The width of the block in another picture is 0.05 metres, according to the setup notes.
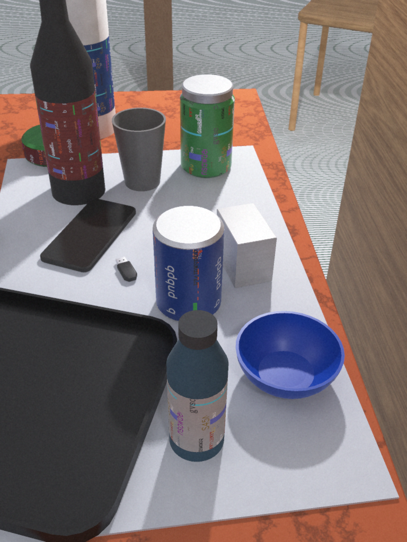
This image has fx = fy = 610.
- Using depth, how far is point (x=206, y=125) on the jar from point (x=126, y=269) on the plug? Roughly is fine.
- Roughly 0.25 metres in a straight line.
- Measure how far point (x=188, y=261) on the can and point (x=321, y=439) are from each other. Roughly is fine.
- About 0.21 metres apart.
